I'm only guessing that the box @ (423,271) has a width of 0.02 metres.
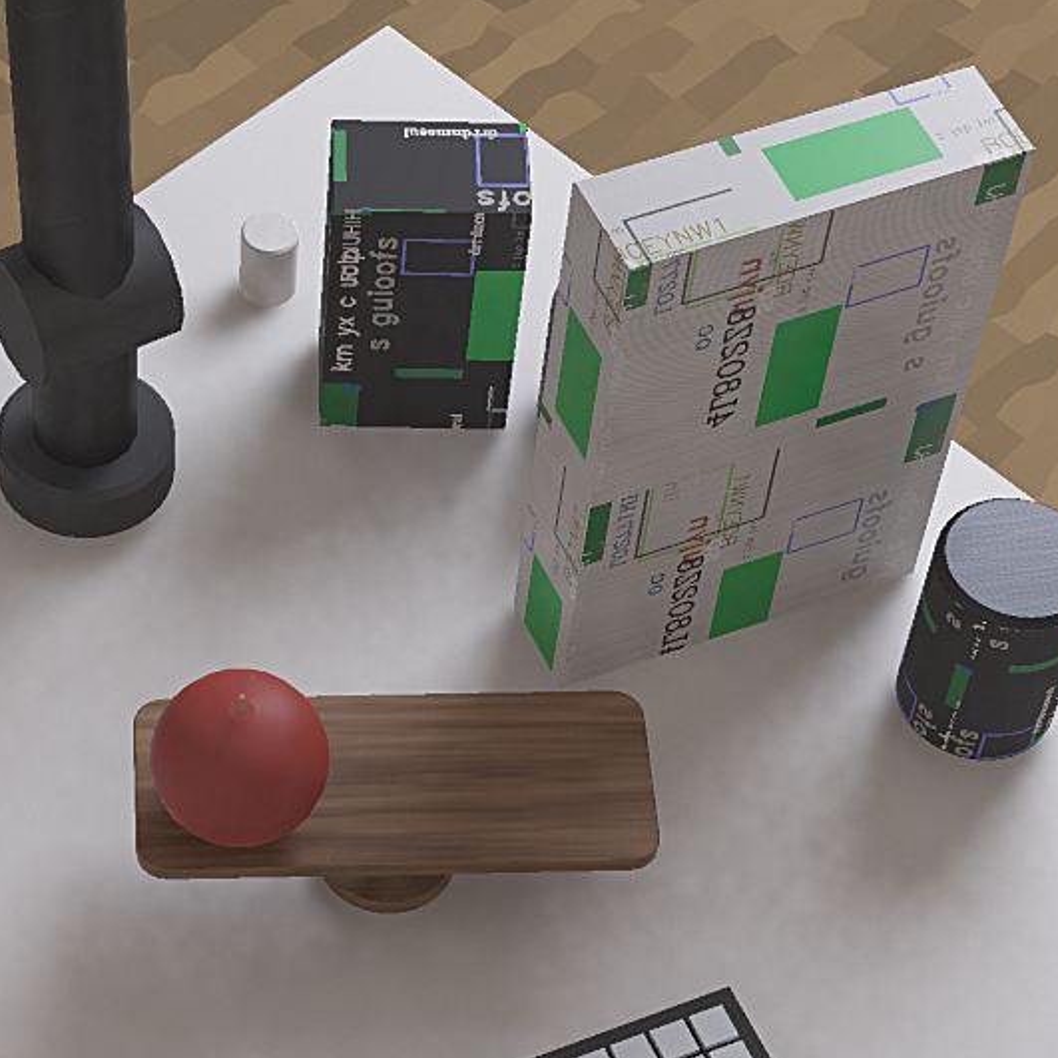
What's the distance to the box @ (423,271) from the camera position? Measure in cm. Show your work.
True size ≈ 9.4 cm
Endpoints: (323, 271), (522, 277)
Size in pixels = √((522 - 323)² + (277 - 271)²) = 199 px
Focal length ≈ 3500 px
Distance = focal length · true size / size in pixels = 3500 · 9.4 / 199 = 165.3 cm
